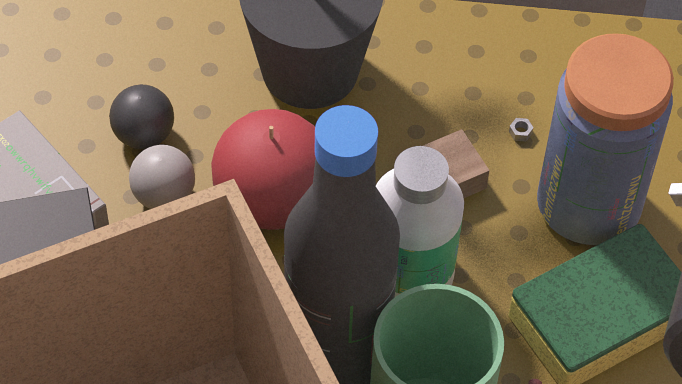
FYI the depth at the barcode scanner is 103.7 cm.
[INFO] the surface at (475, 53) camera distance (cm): 121
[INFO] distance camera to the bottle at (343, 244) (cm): 93.8
